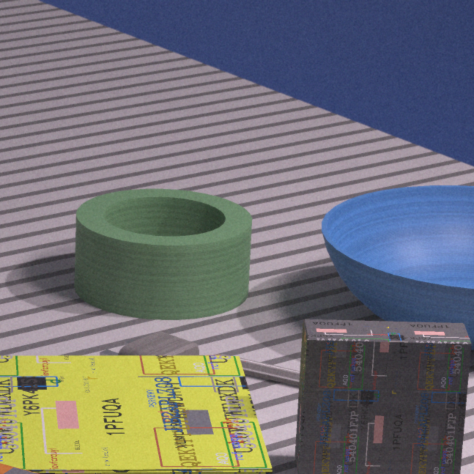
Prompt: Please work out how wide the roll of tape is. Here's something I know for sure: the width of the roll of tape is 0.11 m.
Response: 0.11 m, as you mentioned.

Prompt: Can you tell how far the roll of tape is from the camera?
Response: The camera is 1.51 m from the roll of tape.

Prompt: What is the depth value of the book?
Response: It's 1.28 m away.

